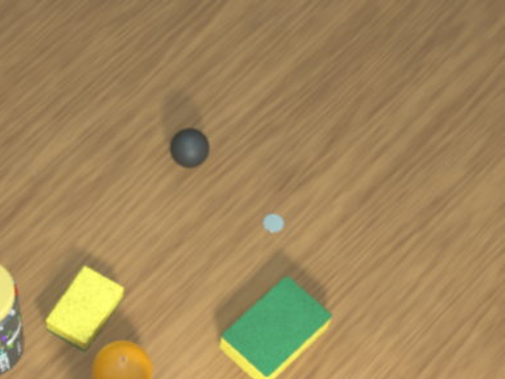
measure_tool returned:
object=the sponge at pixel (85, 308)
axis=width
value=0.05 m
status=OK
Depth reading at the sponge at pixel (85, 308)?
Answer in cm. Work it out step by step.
Real size = 5.0 cm (as stated)
Endpoints: (64, 294), (105, 322)
Size in the image = √((105 - 64)² + (322 - 294)²) = 50 px
Focal length ≈ 1190 px
Depth = focal length · real size / size in the image = 1190 · 5.0 / 50 = 119.0 cm
